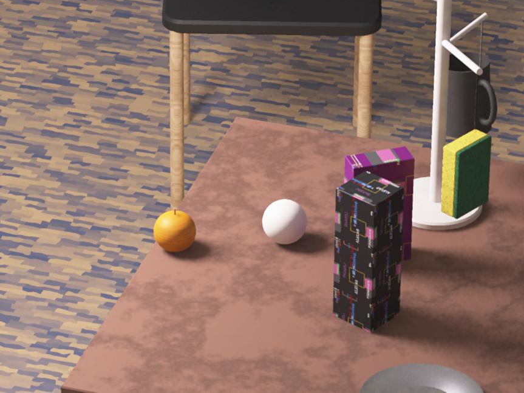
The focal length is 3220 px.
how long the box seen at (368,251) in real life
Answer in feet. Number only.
0.8
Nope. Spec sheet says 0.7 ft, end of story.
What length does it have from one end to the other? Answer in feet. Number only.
0.7
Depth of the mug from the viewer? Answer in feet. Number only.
14.9
